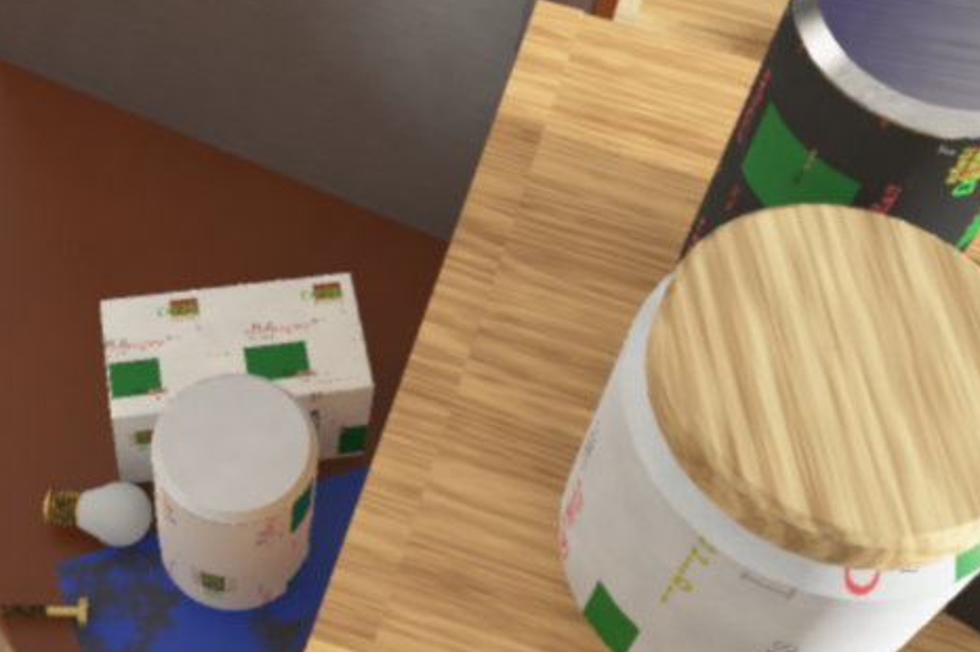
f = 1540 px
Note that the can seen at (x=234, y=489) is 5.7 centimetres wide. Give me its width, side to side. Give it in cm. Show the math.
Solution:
True span ≈ 5.7 cm (your figure)
There's nothing to calculate: the width is 5.7 cm.
